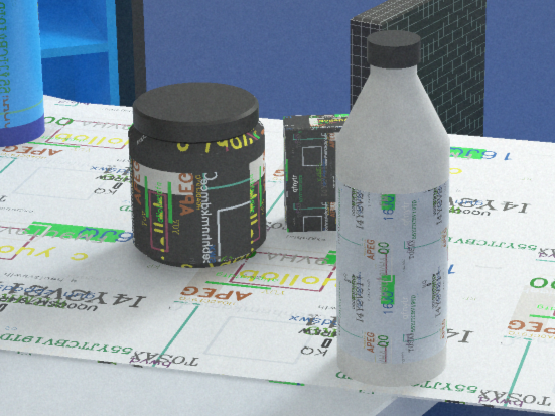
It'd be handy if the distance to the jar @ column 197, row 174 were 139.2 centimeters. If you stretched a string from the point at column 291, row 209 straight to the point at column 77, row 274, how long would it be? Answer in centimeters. Approximately 15.4 cm.
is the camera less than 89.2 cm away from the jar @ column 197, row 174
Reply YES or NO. NO
